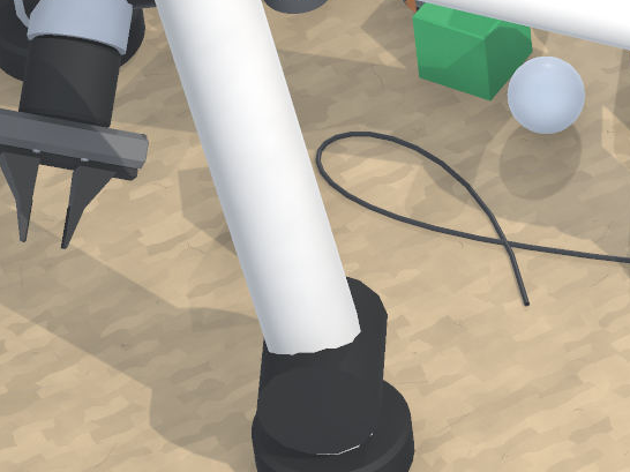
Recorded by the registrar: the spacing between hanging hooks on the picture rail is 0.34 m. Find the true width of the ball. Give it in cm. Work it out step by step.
Depth ≈ 339.8 cm
Edges: (508, 95), (584, 95)
Size in the image = 584 − 508 = 76 px
Focal length ≈ 4660 px
True size = depth × size in the image / focal length = 339.8 × 76 / 4660 = 5.5 cm
